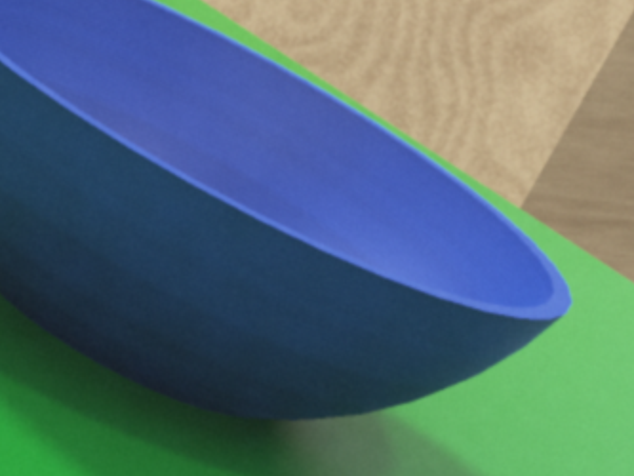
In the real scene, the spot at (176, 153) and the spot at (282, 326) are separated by 9 cm, point to point.
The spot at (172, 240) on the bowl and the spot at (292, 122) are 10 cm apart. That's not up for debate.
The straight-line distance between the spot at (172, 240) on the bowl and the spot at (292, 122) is 10 cm.
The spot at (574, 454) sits 56 cm from the camera.
